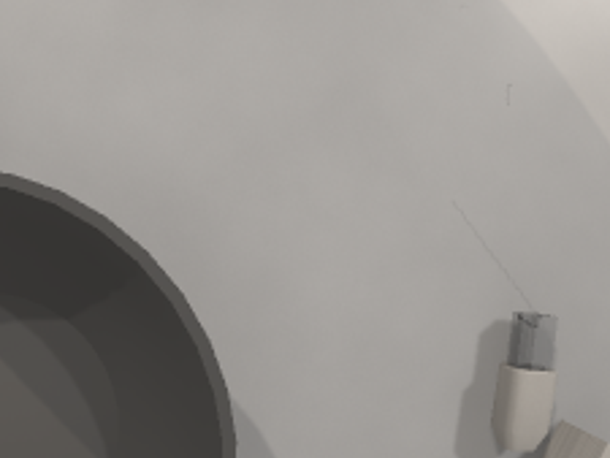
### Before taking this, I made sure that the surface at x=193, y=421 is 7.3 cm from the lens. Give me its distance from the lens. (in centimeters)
7.3

